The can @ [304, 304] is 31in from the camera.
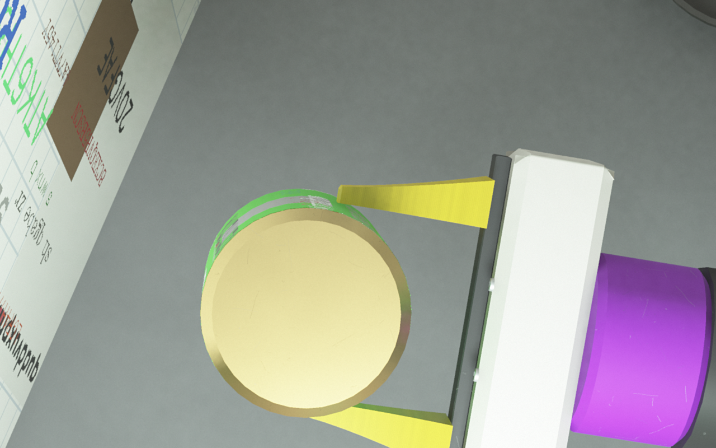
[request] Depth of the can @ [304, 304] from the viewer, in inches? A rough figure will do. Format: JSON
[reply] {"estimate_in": 31}
